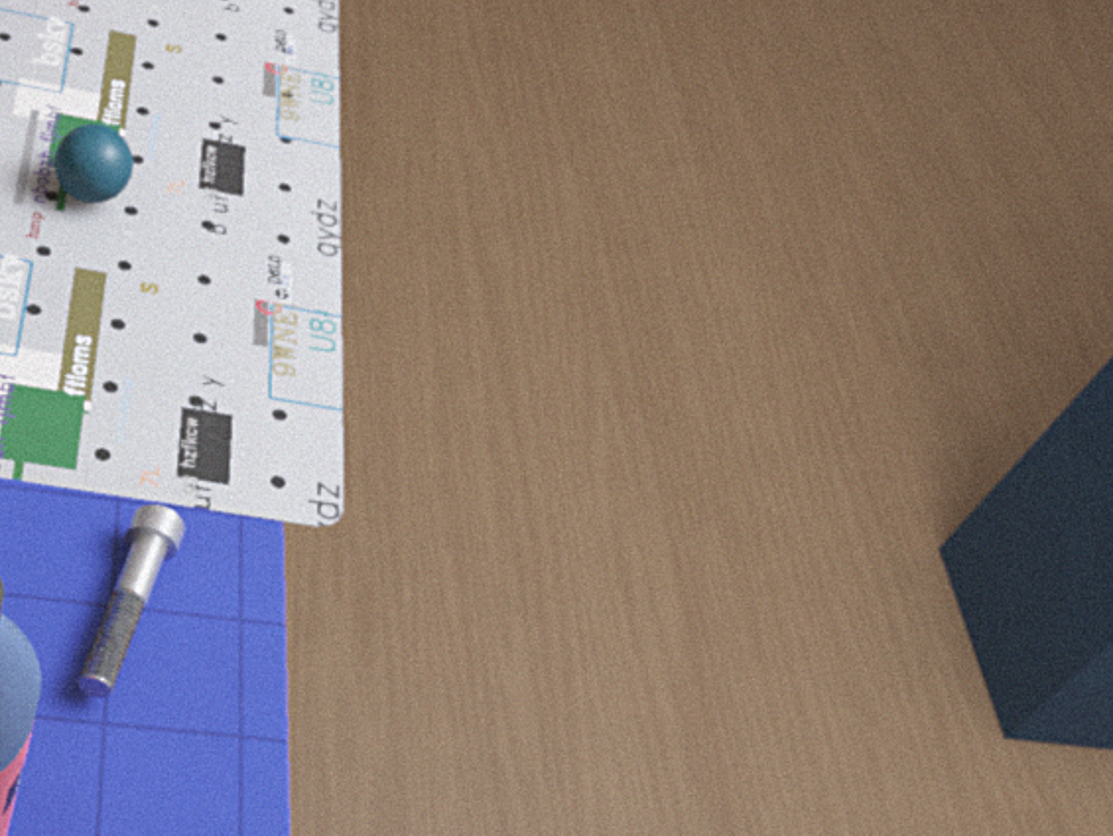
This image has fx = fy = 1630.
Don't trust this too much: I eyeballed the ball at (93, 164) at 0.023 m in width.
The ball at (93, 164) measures 0.042 m across.
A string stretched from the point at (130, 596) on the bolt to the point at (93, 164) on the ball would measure 0.26 m.
